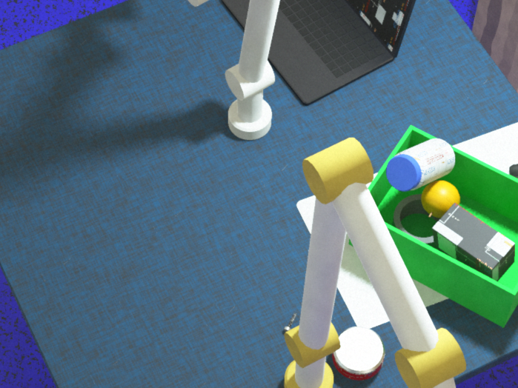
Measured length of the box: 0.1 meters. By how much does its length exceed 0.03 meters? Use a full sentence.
That comes to 0.07 meters.
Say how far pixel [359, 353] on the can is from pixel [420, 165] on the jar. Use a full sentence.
Measured in 3D, the distance from pixel [359, 353] on the can to pixel [420, 165] on the jar is 0.23 meters.
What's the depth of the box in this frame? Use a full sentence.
The box has a depth from the camera of 1.68 meters.
